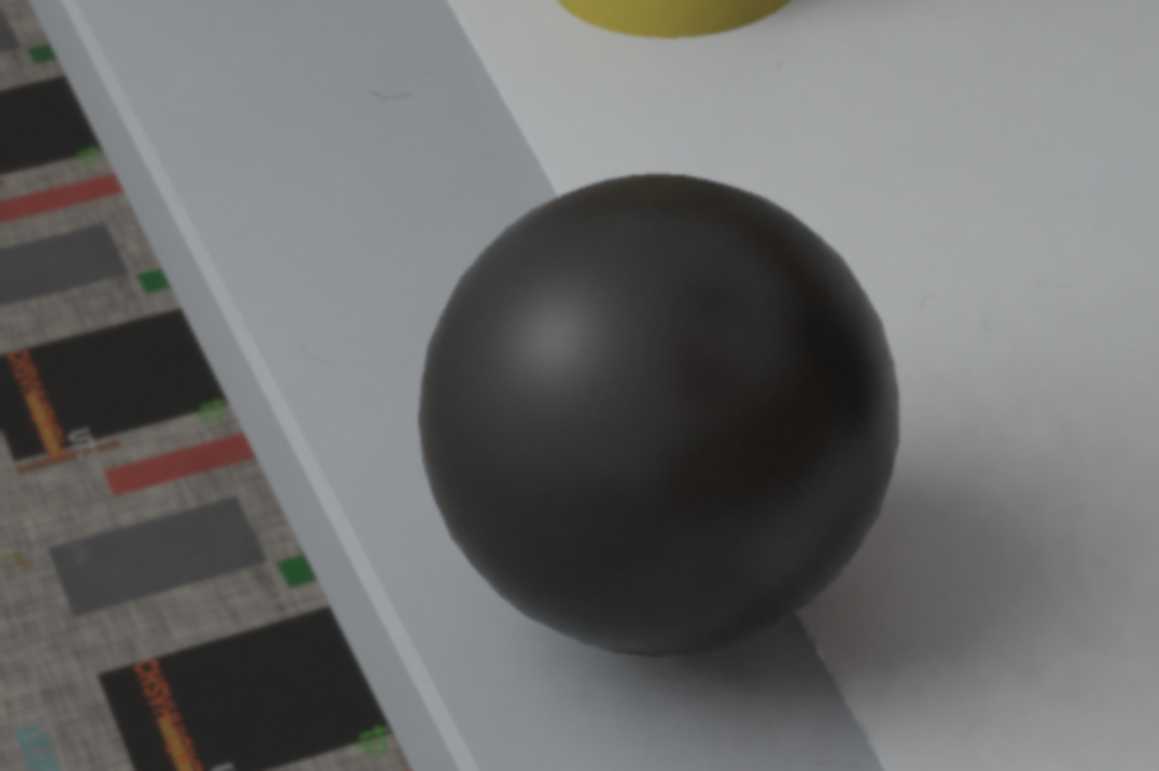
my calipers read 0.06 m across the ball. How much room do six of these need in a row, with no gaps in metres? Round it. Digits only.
0.36
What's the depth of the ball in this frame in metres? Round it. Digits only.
0.35
